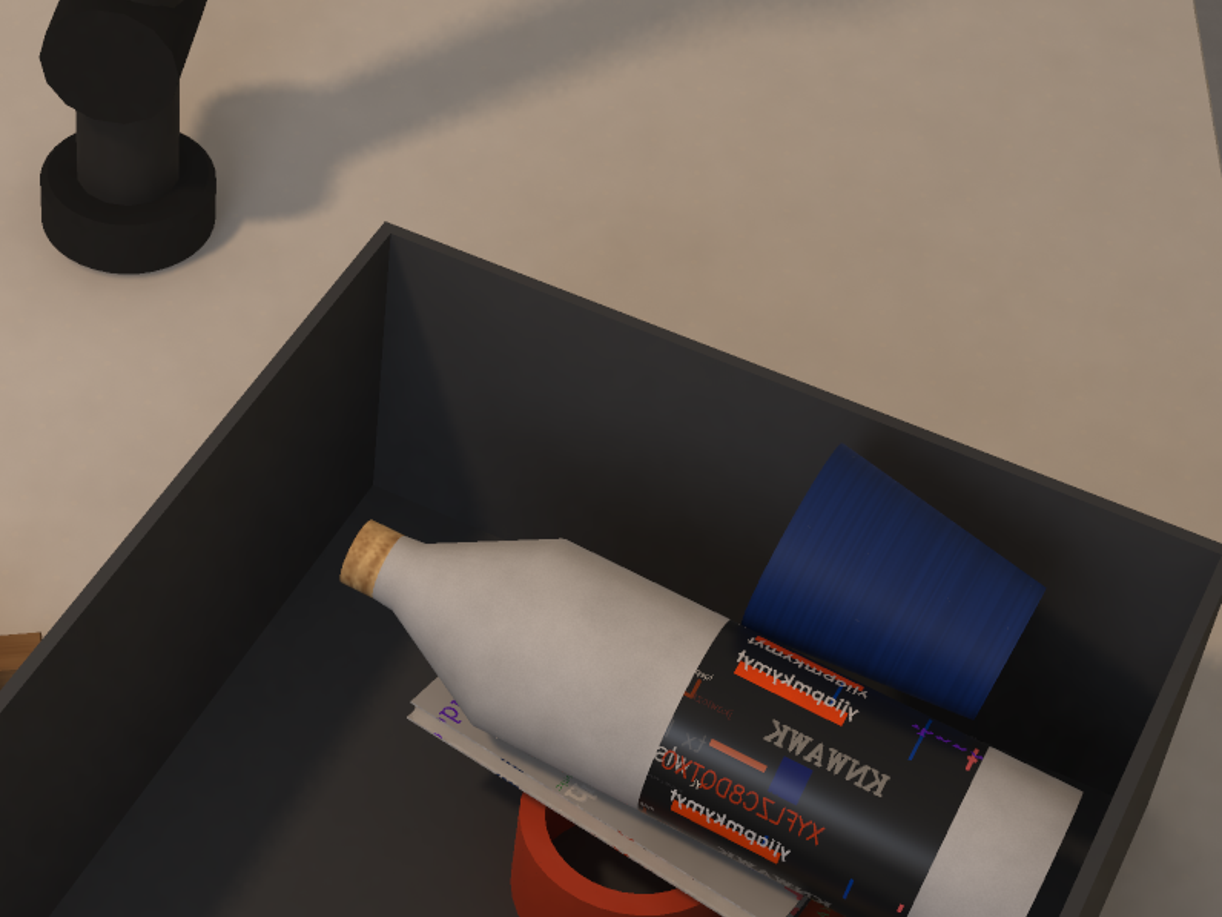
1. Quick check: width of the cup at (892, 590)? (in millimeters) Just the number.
101
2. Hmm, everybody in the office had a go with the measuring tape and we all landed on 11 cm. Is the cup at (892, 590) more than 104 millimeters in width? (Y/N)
Y.
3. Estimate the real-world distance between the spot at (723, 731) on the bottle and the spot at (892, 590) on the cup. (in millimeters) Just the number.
99
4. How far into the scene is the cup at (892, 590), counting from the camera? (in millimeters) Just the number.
1319
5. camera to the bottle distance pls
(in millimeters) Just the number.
1306
